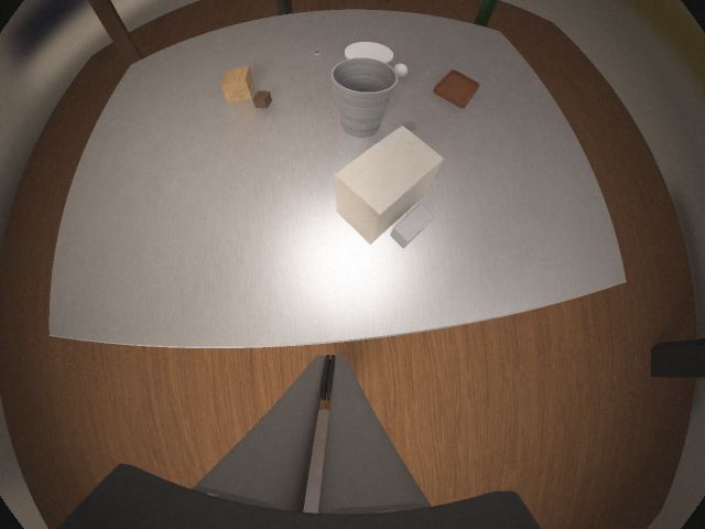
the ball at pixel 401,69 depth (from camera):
361 mm
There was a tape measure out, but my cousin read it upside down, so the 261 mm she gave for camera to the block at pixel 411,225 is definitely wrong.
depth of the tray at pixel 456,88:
378 mm
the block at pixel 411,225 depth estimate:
284 mm
